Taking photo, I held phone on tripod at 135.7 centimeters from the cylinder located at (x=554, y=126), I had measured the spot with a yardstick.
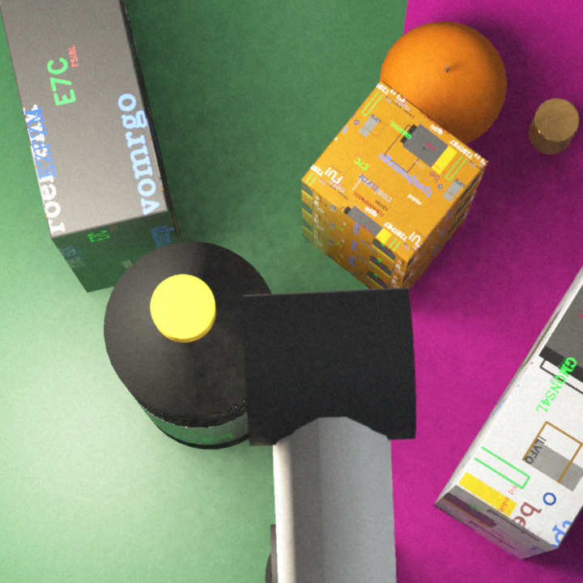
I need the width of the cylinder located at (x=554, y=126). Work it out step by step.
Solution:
Depth = 135.7 cm, as given
Endpoints: (534, 116), (572, 135)
Size in pixels = √((572 - 534)² + (135 - 116)²) = 42 px
Focal length ≈ 2310 px
True size = depth × size in pixels / focal length = 135.7 × 42 / 2310 = 2.5 cm
